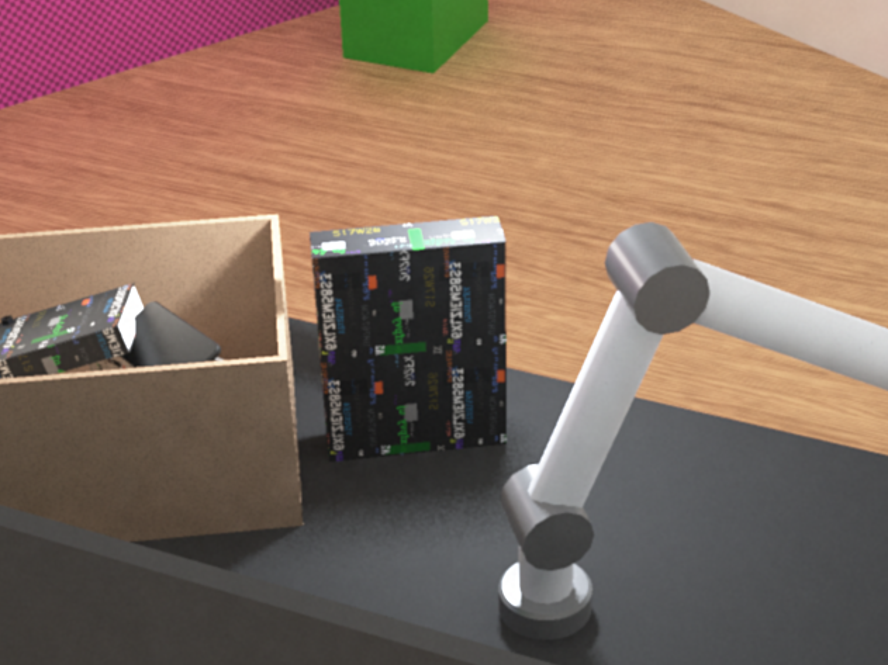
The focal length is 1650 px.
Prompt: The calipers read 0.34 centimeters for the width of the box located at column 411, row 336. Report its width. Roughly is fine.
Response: Roughly 20 centimeters. The 0.34 centimeters figure must have the wrong number or unit.

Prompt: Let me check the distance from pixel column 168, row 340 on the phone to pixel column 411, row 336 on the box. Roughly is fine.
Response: 26 centimeters

